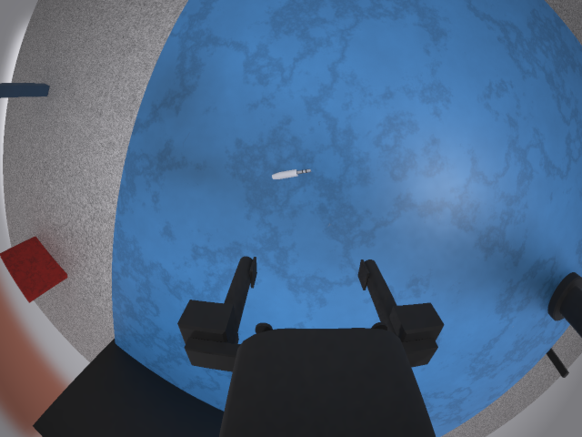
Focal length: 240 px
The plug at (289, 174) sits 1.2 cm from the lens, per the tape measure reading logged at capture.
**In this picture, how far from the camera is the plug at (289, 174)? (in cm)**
It looks closer to 23.2 cm, so I'd double-check that 1.2 cm.

